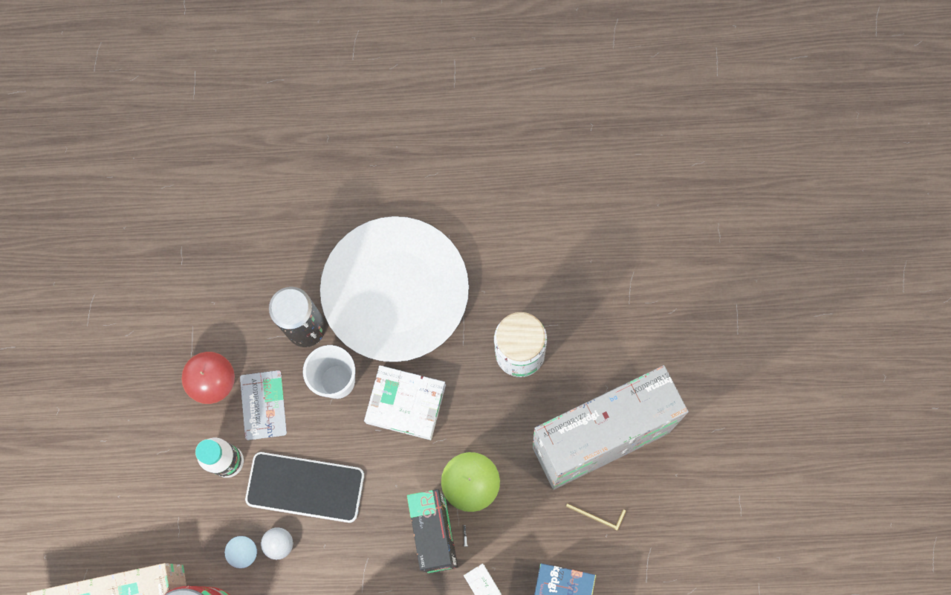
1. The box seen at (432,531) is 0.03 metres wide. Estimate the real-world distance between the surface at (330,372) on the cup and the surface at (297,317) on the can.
0.1 metres
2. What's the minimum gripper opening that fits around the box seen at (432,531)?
0.03 metres
